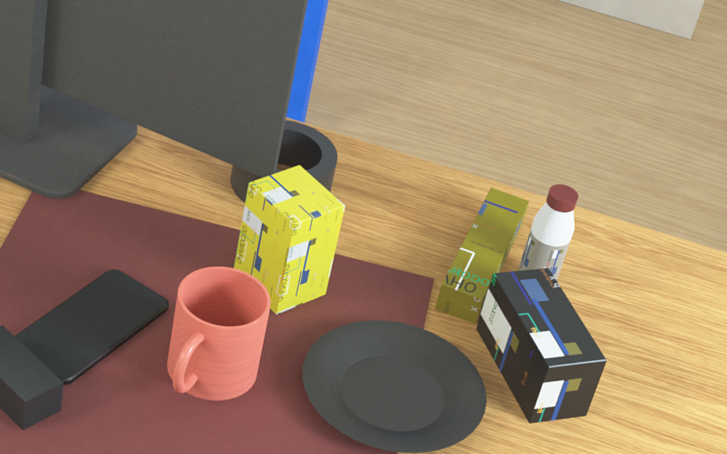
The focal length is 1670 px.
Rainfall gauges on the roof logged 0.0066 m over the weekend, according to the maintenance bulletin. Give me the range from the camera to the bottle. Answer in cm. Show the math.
Real size ≈ 9.2 cm
Edges: (539, 268), (566, 185)
Size in pixels = √((566 − 539)² + (268 − 185)²) = 87 px
Depth = focal length × real size ÷ size in pixels = 1670 × 9.2 ÷ 87 = 176.6 cm
